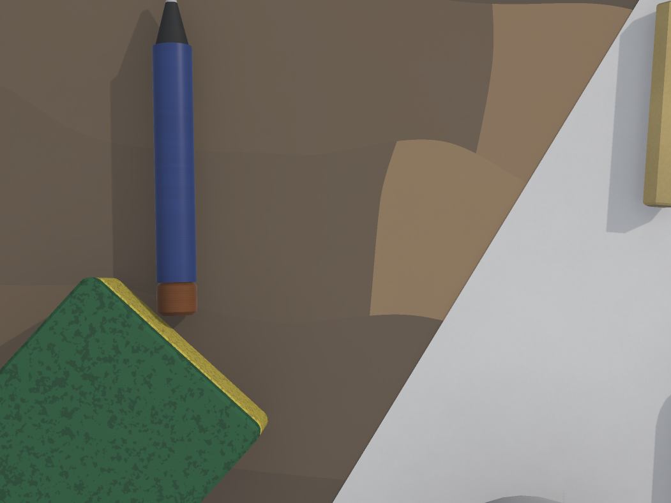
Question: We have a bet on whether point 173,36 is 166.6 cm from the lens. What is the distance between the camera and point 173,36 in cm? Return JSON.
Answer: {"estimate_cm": 28.2}

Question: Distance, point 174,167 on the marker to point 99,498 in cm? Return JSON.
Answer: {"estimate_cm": 9}

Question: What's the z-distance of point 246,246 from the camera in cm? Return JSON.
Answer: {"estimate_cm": 28.9}

